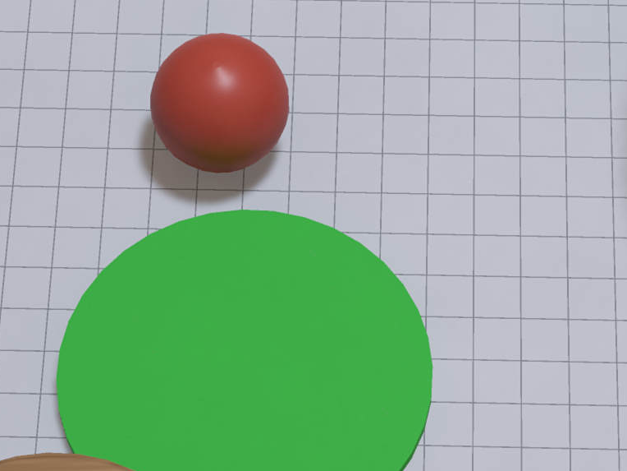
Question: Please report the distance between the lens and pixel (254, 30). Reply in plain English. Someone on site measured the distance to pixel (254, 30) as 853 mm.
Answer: You said it's 853 mm.

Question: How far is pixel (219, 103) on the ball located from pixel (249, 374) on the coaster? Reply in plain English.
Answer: It comes to 76 mm.

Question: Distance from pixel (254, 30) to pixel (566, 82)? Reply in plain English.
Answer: I get 94 mm.

